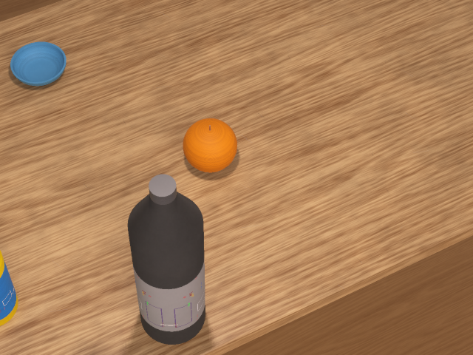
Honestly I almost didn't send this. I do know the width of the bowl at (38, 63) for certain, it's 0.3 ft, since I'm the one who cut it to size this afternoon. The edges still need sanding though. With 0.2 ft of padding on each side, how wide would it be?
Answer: 0.7 ft.
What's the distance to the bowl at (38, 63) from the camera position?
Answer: Around 5.4 ft.
